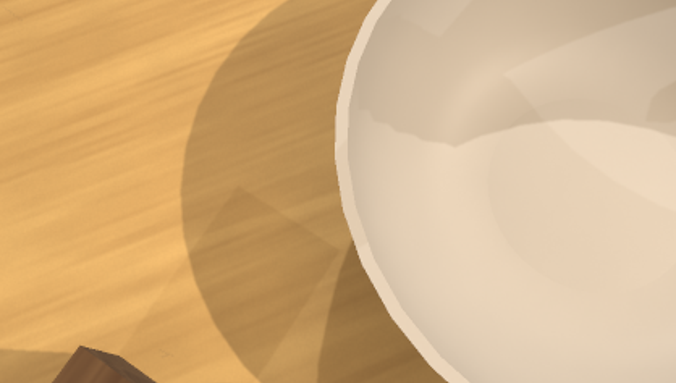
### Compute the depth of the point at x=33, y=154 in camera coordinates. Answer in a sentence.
The range from the camera to the point at x=33, y=154 is 0.209 m.

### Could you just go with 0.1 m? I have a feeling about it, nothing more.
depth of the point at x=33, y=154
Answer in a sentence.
Along the camera's viewing axis, the point at x=33, y=154 is 0.209 m out.

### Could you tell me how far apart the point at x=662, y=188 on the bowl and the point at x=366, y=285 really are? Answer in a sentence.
Going straight from the point at x=662, y=188 on the bowl to the point at x=366, y=285 covers 0.091 m.

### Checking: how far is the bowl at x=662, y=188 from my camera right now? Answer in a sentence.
The depth of the bowl at x=662, y=188 is 0.204 m.

